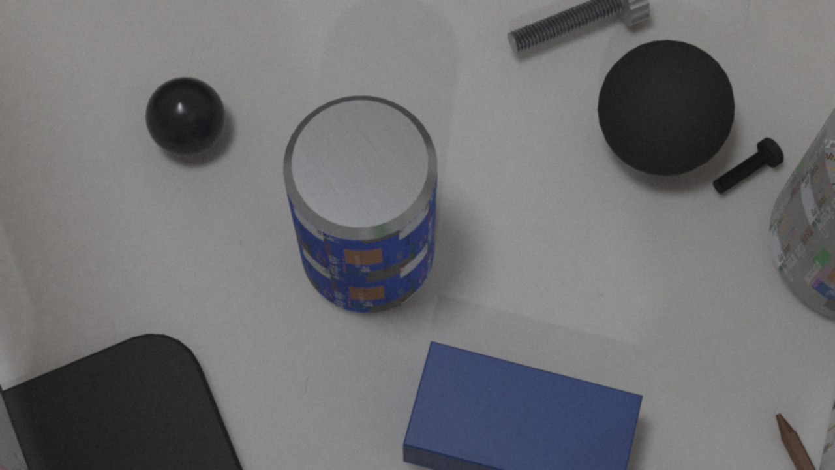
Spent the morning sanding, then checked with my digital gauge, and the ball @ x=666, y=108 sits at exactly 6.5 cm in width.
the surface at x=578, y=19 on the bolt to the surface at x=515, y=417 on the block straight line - 21.6 cm
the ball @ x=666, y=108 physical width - 6.5 cm
